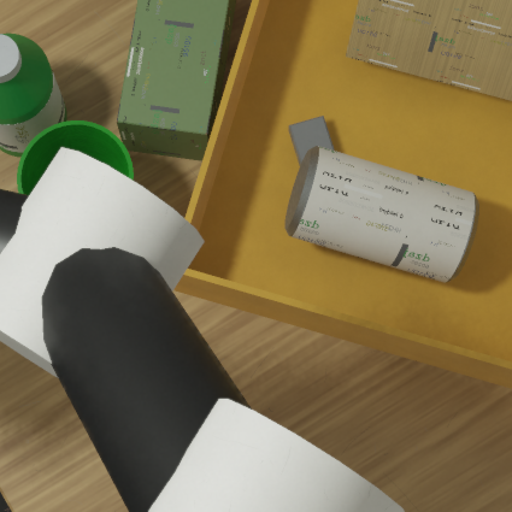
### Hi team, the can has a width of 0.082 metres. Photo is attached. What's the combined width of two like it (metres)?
0.164 metres

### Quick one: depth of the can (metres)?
1.49 metres

